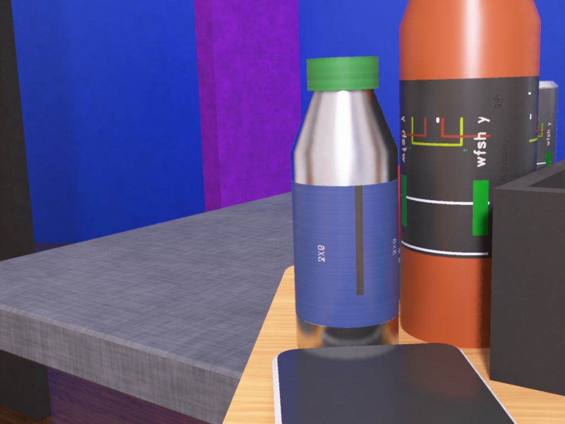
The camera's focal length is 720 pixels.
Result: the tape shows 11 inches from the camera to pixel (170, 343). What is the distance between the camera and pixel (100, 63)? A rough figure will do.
109 inches.

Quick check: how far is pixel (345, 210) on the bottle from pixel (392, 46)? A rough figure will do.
Straight line: 95 inches.

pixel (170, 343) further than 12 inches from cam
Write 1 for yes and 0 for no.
0

